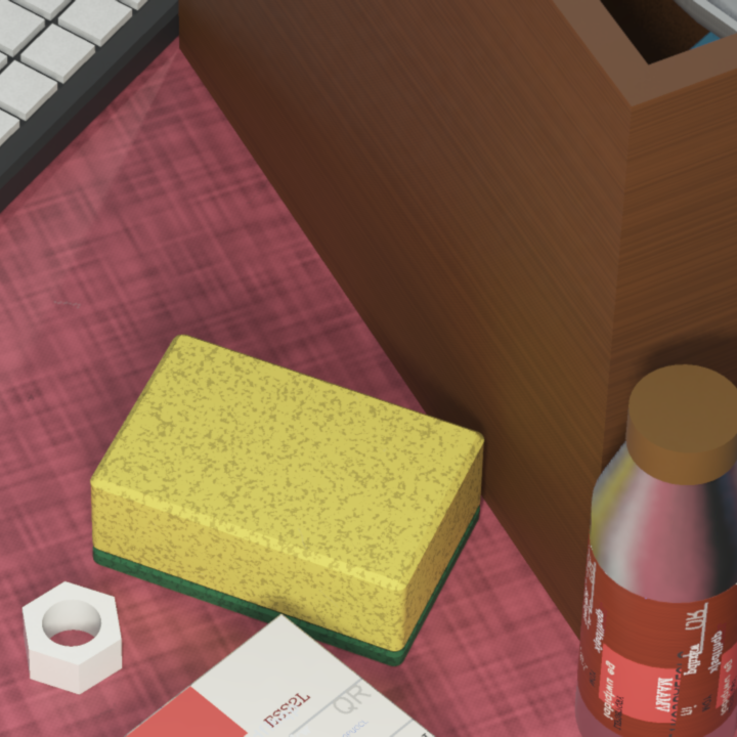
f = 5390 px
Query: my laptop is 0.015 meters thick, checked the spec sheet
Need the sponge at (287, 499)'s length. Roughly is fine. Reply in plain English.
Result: The overall length of the sponge at (287, 499) works out to 0.1 meters.
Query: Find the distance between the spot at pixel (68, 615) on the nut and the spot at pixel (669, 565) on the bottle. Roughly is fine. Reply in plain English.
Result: The straight-line distance between the spot at pixel (68, 615) on the nut and the spot at pixel (669, 565) on the bottle is 0.2 meters.
